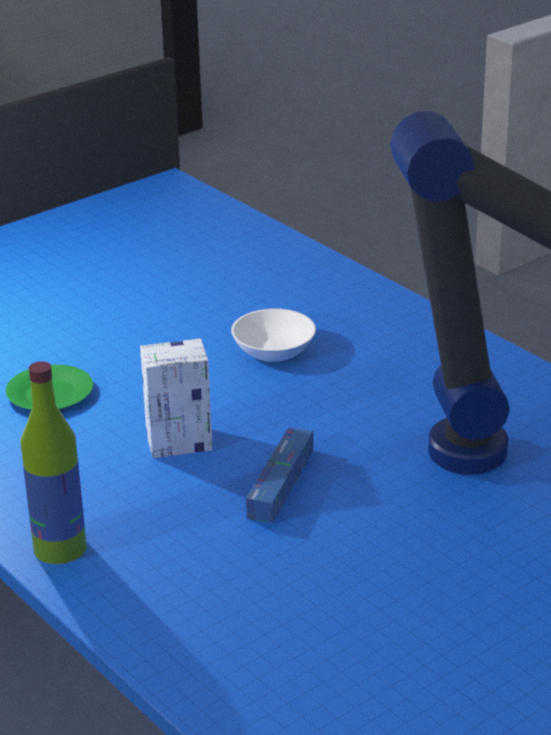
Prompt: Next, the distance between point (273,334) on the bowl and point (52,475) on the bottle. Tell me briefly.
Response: Just about 0.7 m.

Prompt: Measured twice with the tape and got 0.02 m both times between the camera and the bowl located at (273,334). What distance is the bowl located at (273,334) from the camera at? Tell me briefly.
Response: That 0.02 m doesn't fit this picture. I'd estimate 2.7 m.

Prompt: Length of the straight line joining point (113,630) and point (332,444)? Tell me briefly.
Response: It's about 0.5 m.

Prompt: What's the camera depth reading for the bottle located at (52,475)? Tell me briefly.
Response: Maybe 2.1 m.

